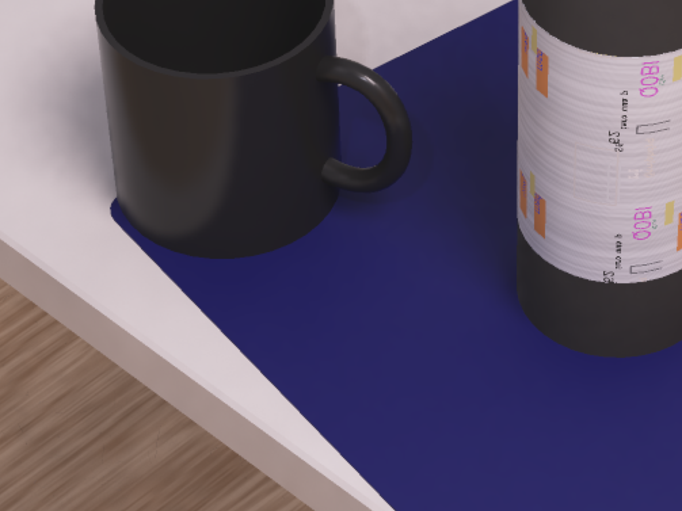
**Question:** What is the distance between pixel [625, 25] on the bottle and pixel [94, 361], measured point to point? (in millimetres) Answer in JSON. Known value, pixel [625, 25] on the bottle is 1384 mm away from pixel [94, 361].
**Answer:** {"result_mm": 1384}

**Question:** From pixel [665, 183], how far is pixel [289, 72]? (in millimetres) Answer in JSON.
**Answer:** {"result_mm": 181}

